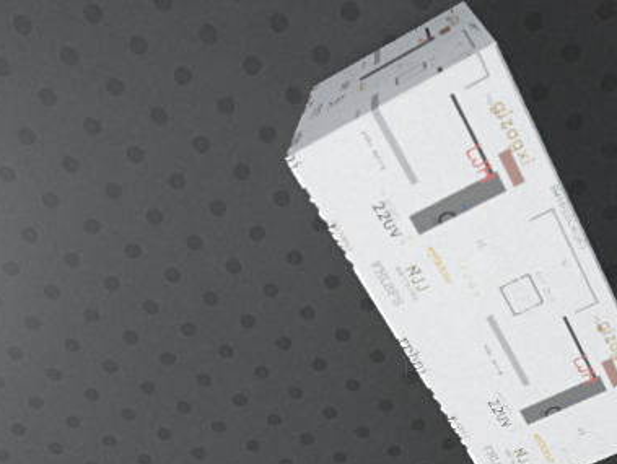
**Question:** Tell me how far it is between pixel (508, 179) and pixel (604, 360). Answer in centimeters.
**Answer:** Around 5.9 cm.

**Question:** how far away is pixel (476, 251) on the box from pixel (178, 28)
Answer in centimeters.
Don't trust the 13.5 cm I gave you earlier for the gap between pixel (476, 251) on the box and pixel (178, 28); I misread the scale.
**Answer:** They're about 12.9 cm apart.

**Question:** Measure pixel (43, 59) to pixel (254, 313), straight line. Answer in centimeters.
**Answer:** It comes to 11.2 cm.

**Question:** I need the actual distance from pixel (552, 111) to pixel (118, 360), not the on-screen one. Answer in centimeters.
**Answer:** About 18.8 cm.

